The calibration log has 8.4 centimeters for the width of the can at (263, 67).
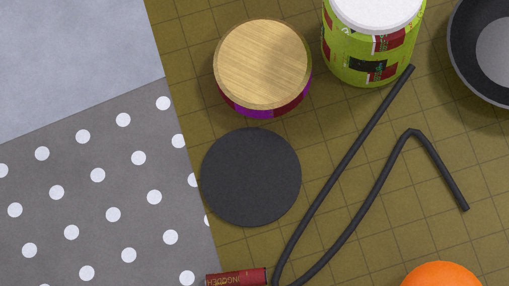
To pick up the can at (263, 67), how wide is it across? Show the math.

Real size: about 8.4 cm (given)
There's nothing to calculate: the width is 8.4 cm.
